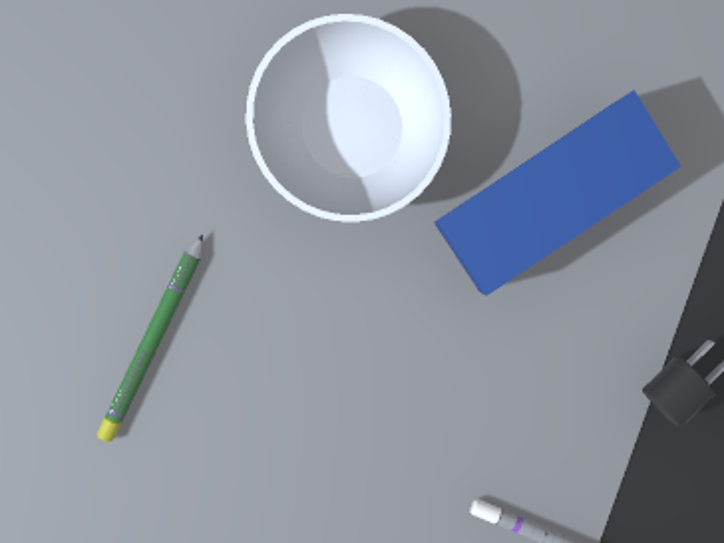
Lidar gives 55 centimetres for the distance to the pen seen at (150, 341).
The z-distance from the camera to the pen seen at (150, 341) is 55 centimetres.
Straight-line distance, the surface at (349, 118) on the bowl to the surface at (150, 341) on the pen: 18 centimetres.
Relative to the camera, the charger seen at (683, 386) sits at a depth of 52 centimetres.
